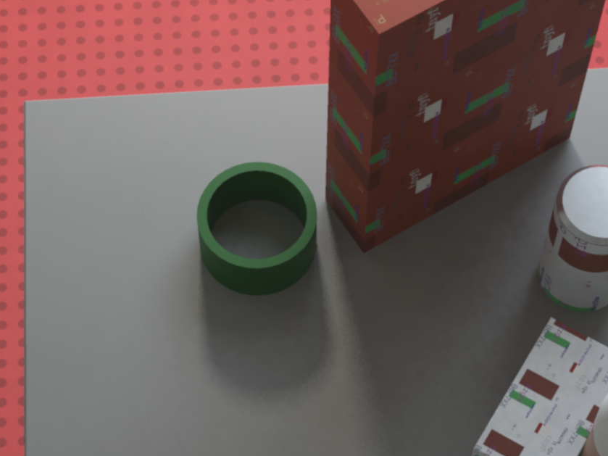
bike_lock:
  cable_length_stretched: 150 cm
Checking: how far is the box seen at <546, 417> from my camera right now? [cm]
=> 129 cm.
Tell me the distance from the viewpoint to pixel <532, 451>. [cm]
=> 128 cm.
